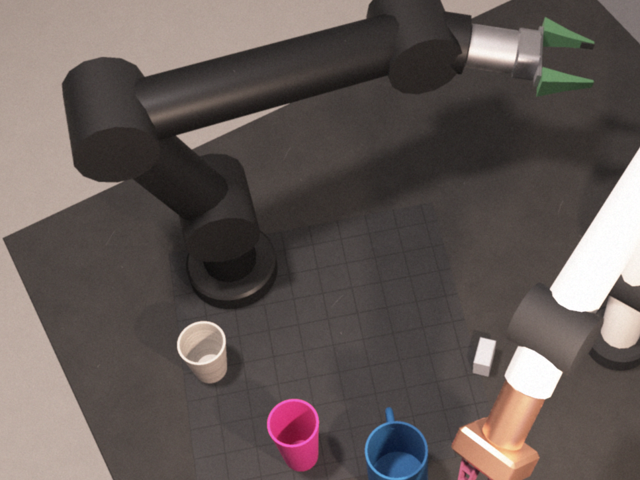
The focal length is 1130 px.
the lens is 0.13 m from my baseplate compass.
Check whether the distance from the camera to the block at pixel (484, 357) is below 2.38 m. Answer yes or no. Yes
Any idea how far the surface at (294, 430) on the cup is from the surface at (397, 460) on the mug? About 0.14 m
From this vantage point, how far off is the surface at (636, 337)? About 1.54 m
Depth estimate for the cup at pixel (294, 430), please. About 1.53 m
